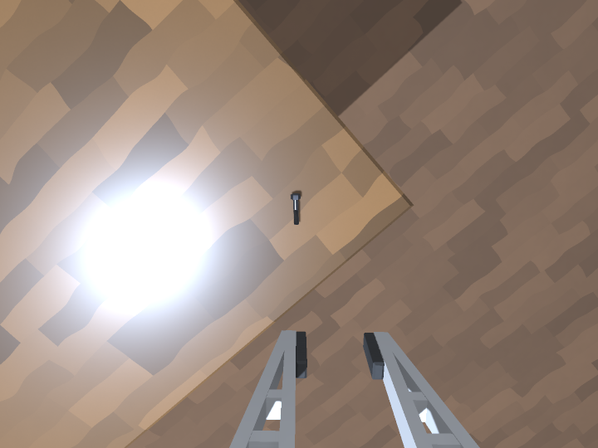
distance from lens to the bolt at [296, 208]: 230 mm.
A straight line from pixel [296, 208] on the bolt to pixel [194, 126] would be 66 mm long.
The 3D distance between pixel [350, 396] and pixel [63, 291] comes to 935 mm.
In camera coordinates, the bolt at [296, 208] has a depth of 230 mm.
